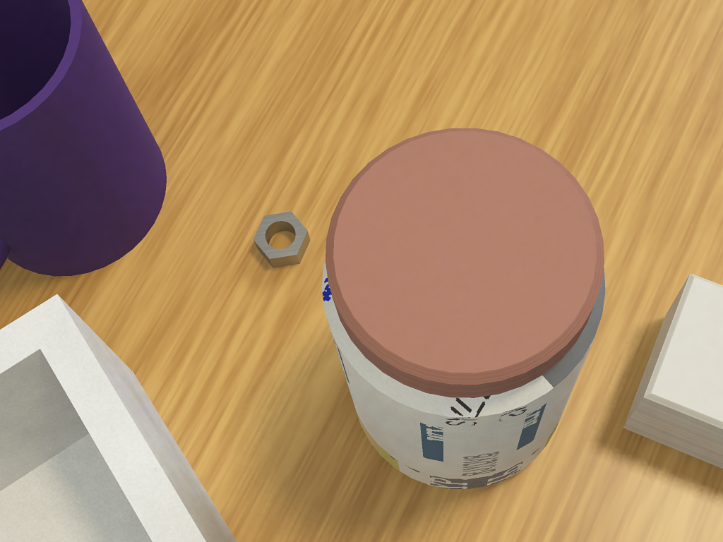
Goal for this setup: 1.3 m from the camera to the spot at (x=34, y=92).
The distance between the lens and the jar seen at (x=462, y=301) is 0.23 m.
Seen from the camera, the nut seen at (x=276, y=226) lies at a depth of 0.37 m.
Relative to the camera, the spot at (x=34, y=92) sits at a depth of 0.38 m.
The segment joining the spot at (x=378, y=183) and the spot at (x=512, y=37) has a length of 0.17 m.
